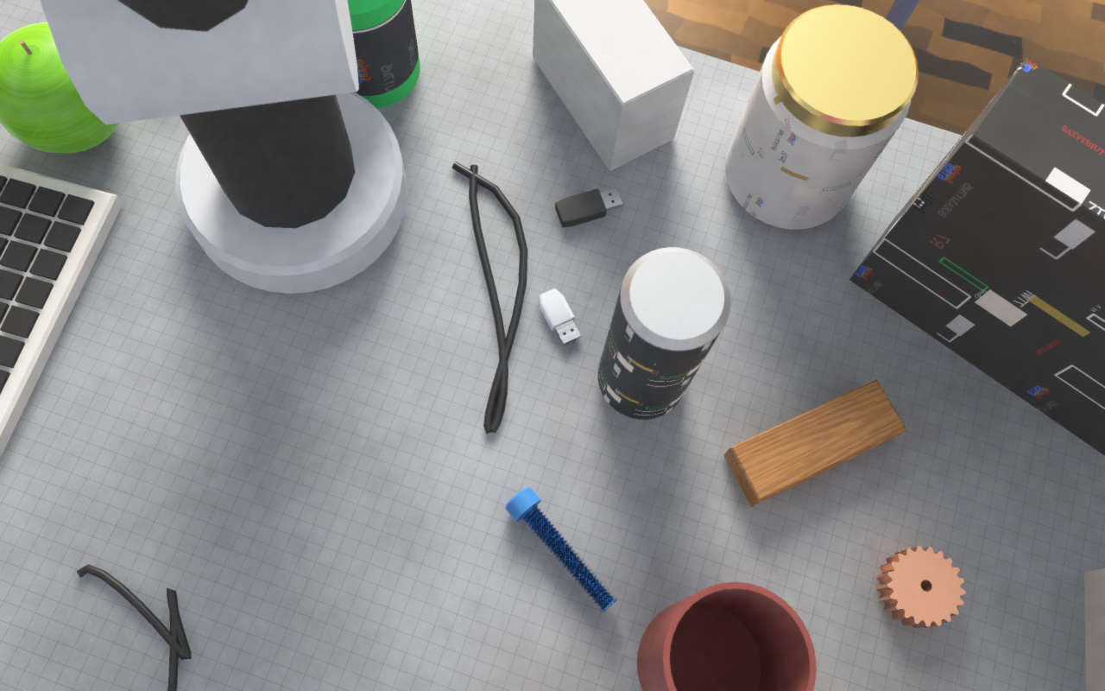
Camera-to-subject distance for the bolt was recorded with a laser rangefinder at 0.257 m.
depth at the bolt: 0.257 m
